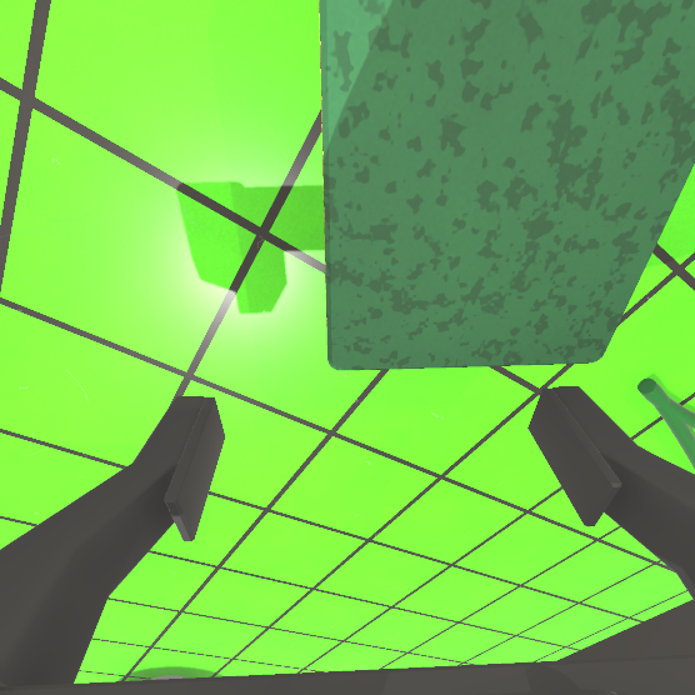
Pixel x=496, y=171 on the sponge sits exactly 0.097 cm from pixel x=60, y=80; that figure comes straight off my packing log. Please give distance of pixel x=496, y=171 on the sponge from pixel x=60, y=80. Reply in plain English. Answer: Roughly 0.097 m. The 0.097 cm figure must have the wrong number or unit.
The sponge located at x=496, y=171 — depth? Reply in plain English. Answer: It's roughly 0.068 m from the lens.
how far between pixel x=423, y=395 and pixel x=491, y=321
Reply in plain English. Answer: That's roughly 0.063 m.
